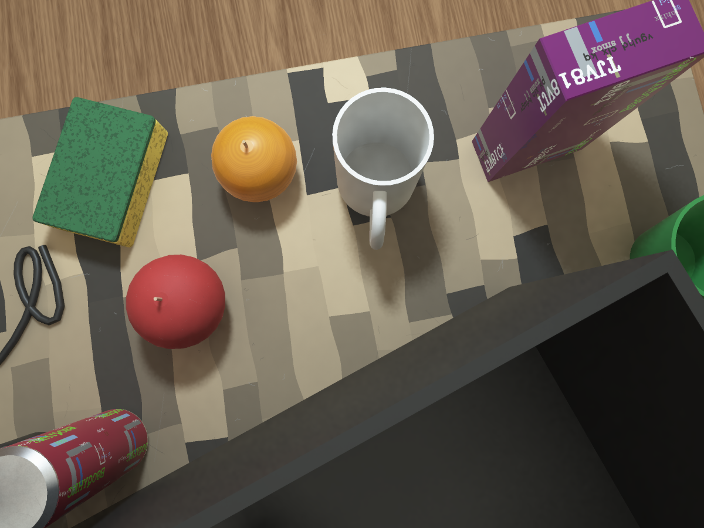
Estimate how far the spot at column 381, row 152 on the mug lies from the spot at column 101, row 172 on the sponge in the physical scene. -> 234 mm
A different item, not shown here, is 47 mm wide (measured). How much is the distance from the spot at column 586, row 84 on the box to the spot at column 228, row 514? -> 282 mm
